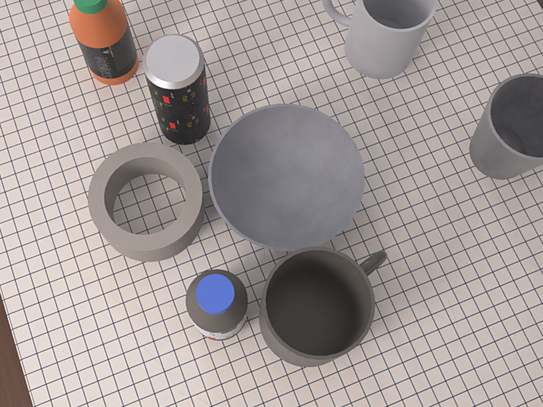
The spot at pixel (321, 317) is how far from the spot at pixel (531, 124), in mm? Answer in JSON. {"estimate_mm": 286}
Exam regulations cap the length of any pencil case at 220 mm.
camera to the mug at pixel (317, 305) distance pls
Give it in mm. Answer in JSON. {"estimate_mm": 634}
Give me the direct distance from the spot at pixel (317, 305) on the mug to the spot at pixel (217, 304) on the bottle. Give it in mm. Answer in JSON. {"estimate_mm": 145}
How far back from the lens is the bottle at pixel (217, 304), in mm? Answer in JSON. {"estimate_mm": 519}
